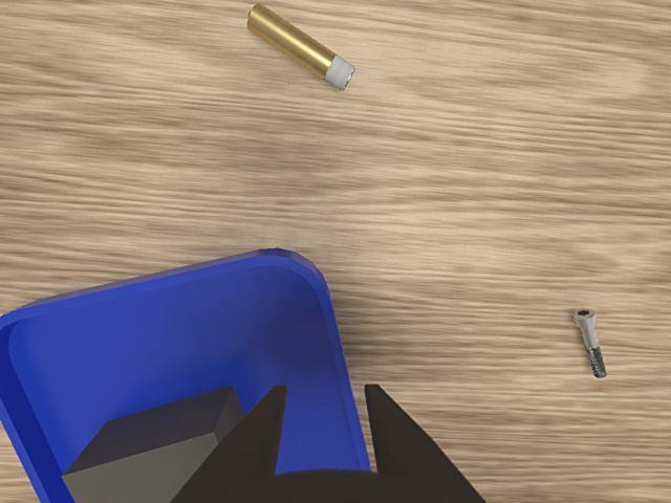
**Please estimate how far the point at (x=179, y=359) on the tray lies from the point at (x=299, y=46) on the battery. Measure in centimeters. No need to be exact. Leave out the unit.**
15

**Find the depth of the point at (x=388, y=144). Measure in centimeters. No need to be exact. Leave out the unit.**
16

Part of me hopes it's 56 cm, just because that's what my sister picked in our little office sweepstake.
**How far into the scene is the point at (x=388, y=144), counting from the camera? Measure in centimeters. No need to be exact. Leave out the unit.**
16

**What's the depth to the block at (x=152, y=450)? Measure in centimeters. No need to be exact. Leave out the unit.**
15

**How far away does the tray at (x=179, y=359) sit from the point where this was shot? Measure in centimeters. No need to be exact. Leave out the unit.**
17

